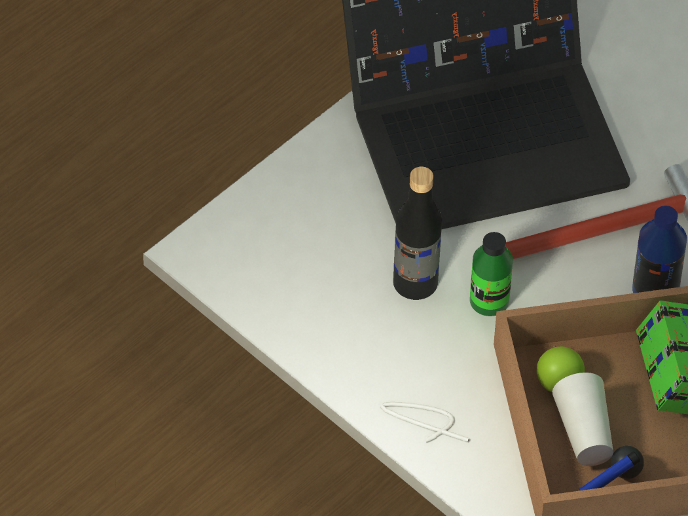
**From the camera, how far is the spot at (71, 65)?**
6.25m

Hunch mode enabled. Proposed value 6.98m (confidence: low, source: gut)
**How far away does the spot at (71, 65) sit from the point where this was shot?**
6.25m

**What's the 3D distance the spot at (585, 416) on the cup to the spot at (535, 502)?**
0.13m

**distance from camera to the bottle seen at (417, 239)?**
4.99m

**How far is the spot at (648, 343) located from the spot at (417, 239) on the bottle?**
0.33m

